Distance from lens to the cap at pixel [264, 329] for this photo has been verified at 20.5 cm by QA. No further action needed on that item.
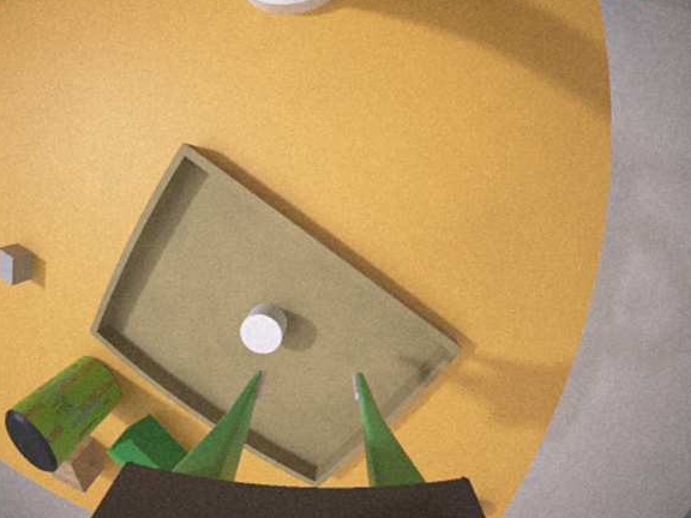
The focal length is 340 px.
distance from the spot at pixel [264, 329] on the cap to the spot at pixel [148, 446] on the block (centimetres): 15.9
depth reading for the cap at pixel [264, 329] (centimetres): 20.5
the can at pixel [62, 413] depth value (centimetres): 16.9
